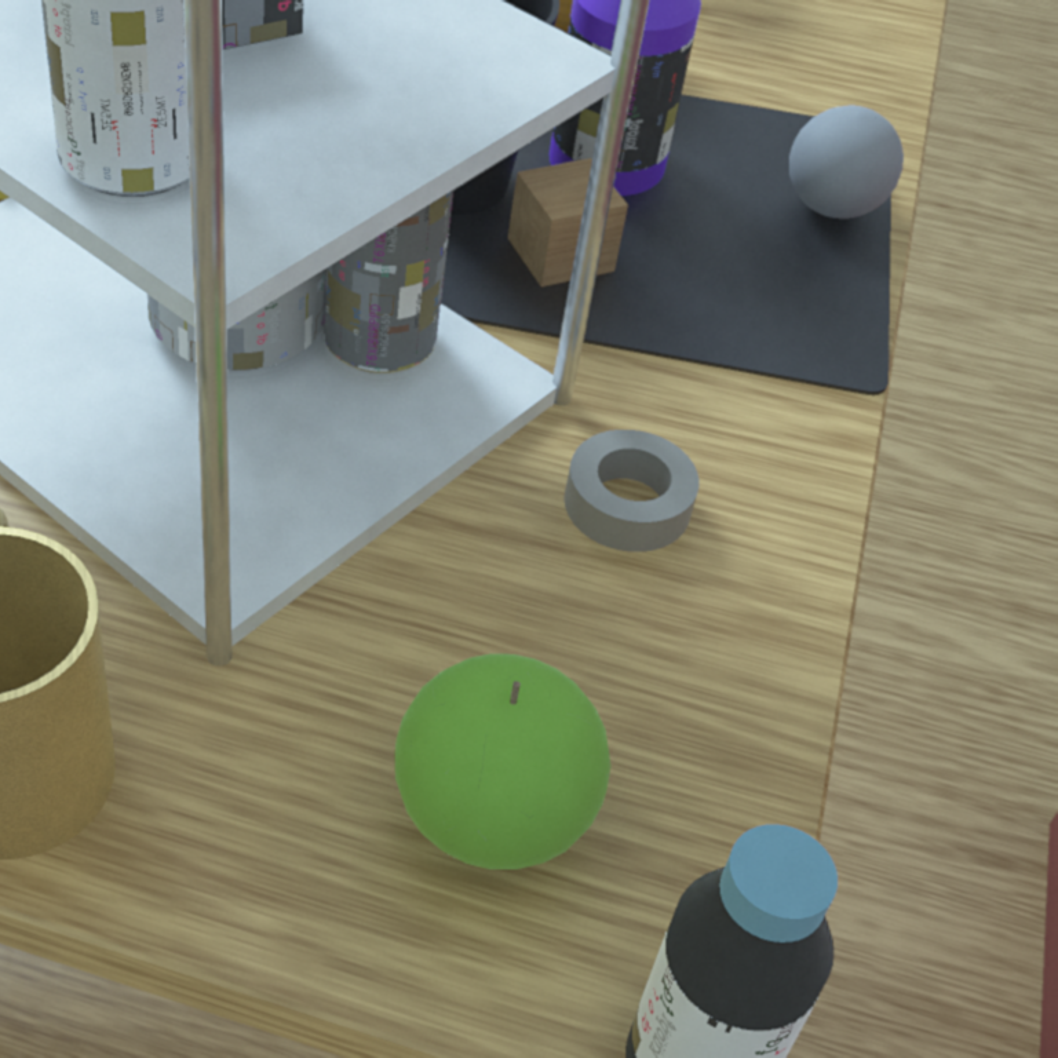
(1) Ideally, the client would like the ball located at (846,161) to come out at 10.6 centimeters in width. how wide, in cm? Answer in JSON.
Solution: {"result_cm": 5.5}
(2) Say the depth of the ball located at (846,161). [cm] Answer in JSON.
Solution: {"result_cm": 82.5}
